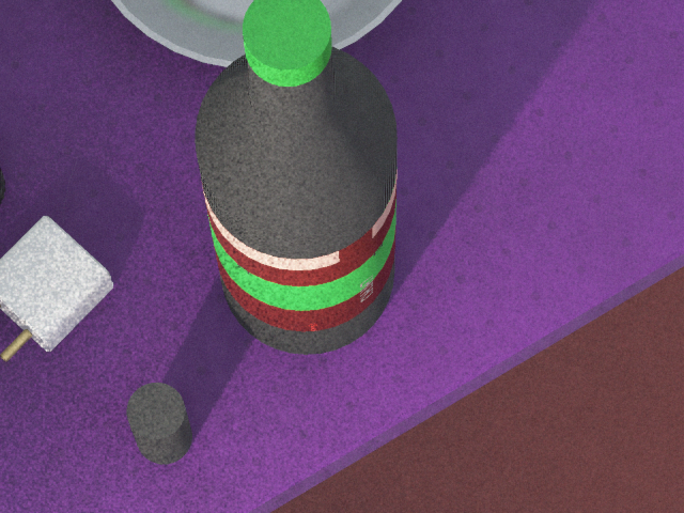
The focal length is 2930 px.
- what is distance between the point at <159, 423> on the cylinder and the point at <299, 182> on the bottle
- roughly 18.2 cm
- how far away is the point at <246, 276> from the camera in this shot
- Around 117.2 cm.
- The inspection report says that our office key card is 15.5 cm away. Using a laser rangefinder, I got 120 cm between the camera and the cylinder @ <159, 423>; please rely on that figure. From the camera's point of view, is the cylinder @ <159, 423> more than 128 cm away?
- No.
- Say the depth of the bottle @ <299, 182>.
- 105.8 cm from the camera.
